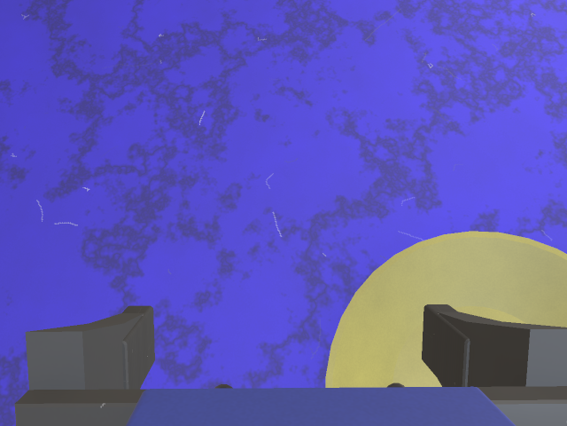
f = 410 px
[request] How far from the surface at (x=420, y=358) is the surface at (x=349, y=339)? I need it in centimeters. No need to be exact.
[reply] 4 centimeters
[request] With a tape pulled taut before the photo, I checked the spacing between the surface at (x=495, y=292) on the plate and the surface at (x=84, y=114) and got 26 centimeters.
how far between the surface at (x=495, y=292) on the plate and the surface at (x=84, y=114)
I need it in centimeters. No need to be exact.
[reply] 26 centimeters
